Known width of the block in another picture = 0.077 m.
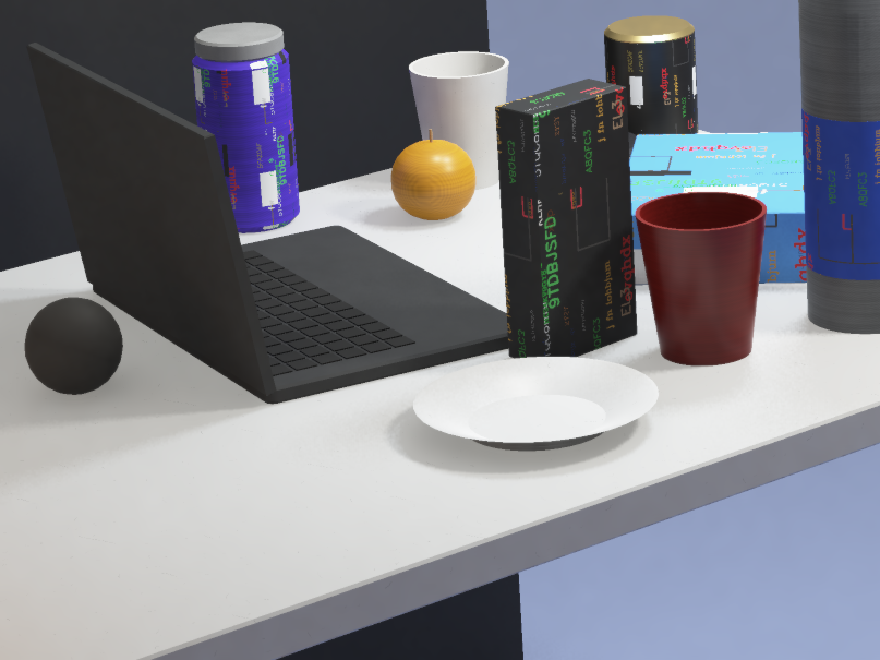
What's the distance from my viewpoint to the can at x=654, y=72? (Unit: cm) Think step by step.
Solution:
Real span ~ 7.3 cm
Edges: (606, 77), (696, 73)
Span in the image = sqrt((696 - 606)**2 + (77 - 73)**2) = 90 px
Focal length ~ 3650 px
Distance from the camera = focal length * real span / span in the image = 3650 * 7.3 / 90 = 296.1 cm
